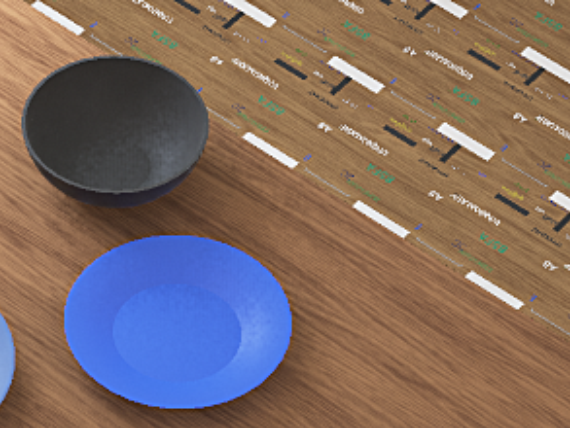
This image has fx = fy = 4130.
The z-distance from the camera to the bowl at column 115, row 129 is 11.5 ft.
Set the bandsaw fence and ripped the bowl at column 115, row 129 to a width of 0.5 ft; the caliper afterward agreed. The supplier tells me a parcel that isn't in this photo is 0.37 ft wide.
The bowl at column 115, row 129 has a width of 0.5 ft.
